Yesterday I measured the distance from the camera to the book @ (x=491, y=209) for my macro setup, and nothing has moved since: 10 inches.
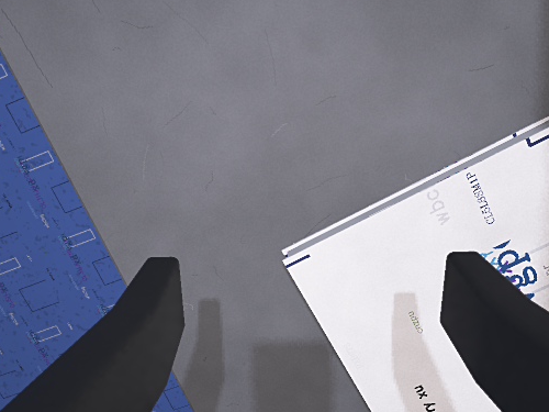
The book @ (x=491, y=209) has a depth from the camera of 10 inches.
